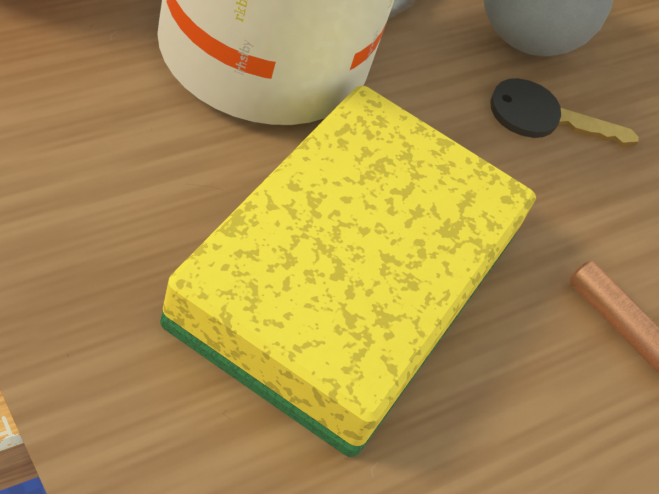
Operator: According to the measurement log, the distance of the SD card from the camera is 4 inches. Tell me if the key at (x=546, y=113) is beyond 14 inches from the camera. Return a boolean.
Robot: true
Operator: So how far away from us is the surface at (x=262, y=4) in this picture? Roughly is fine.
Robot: ~14 inches
